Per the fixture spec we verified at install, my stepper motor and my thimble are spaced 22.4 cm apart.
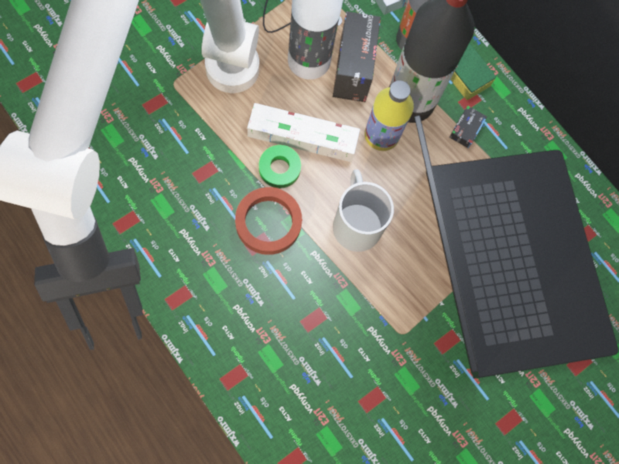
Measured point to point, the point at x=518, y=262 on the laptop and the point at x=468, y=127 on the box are 24.4 cm apart.
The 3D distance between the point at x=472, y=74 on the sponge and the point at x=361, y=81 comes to 20.7 cm.
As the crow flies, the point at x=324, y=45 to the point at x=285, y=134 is 15.5 cm.
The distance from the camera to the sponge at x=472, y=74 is 122.3 cm.
